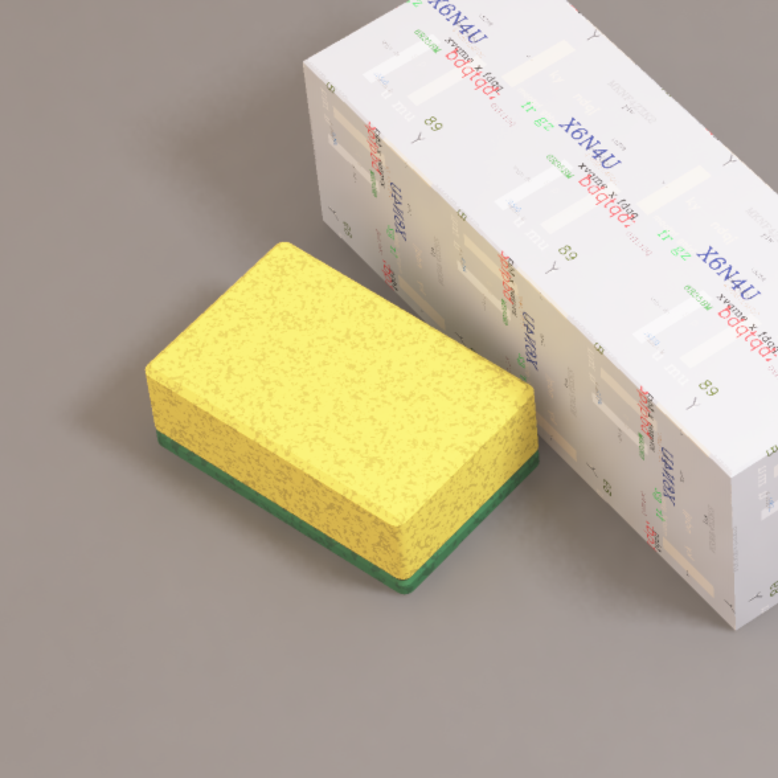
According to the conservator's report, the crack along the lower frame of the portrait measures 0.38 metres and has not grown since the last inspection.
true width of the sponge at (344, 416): 0.07 metres.
